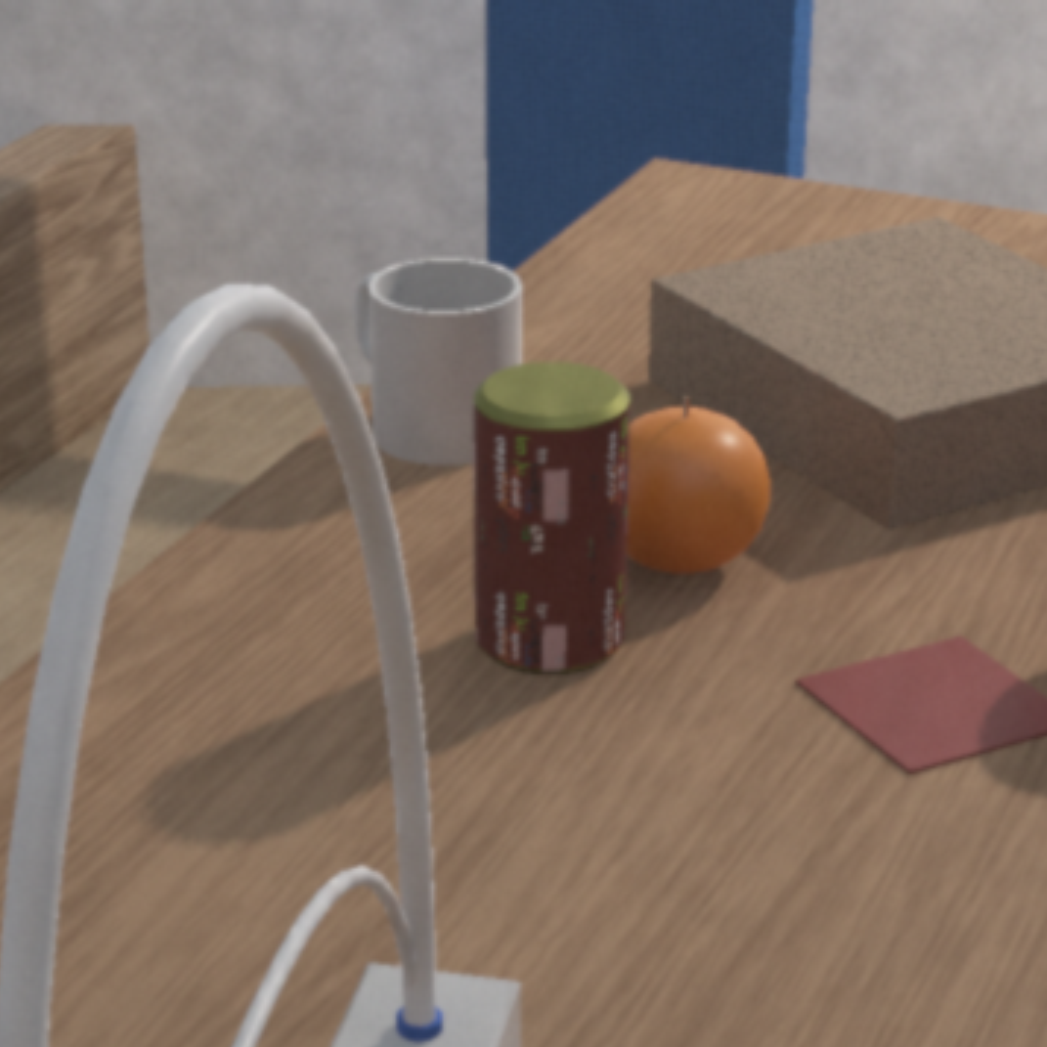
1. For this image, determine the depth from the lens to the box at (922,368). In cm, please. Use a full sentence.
Relative to the camera, the box at (922,368) sits at a depth of 136 cm.
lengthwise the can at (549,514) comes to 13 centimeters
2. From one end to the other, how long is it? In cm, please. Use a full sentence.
The overall length of the can at (549,514) works out to 13 cm.
